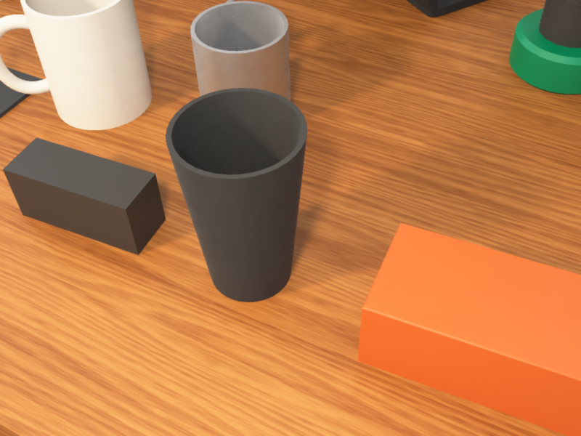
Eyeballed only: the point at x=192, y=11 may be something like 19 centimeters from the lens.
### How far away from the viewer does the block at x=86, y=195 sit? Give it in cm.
Estimated at 43.5 centimeters.

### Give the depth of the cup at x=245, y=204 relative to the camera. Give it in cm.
Around 35.4 centimeters.

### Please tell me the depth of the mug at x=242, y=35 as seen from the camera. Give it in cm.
54.5 centimeters or so.

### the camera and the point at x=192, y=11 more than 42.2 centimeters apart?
Yes

